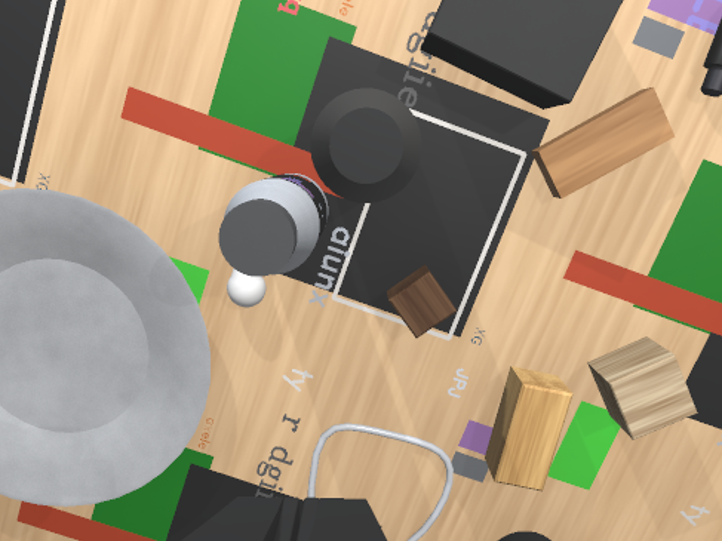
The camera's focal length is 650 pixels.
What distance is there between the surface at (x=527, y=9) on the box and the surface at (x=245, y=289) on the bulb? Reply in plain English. Straight-line distance, the surface at (x=527, y=9) on the box to the surface at (x=245, y=289) on the bulb: 205 mm.
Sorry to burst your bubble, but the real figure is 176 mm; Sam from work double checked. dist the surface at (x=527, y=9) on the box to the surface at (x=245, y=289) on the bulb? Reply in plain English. The 3D distance between the surface at (x=527, y=9) on the box and the surface at (x=245, y=289) on the bulb comes to 176 mm.
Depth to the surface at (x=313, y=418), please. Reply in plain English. The distance from the camera to the surface at (x=313, y=418) is 353 mm.
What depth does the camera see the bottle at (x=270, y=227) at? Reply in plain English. Measured from the camera, the bottle at (x=270, y=227) is 221 mm away.
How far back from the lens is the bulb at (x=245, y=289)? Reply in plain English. The camera depth at the bulb at (x=245, y=289) is 320 mm.
